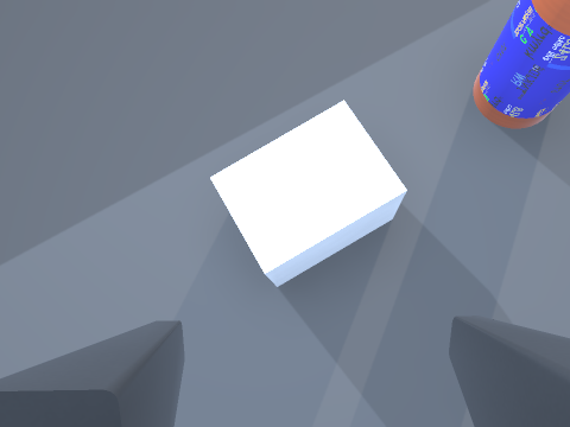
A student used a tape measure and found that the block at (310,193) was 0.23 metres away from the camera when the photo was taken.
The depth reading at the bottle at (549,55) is 0.22 metres.
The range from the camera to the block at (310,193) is 0.23 metres.
